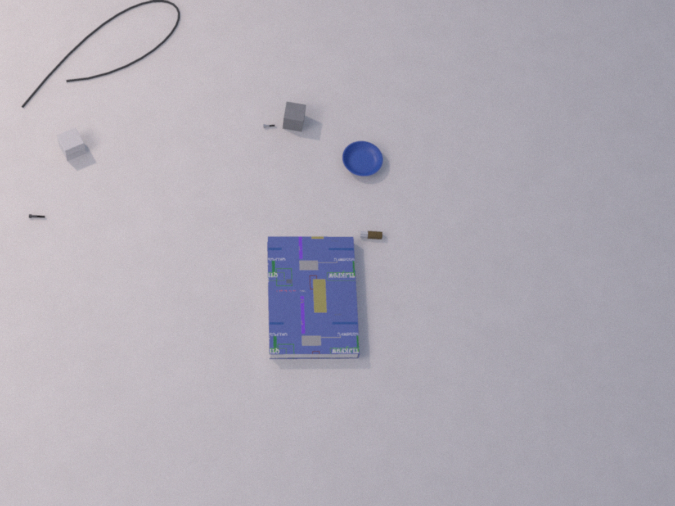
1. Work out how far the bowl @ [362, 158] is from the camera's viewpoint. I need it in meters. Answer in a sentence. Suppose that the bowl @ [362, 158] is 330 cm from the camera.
The camera sees the bowl @ [362, 158] at a depth of 3.3 metres.
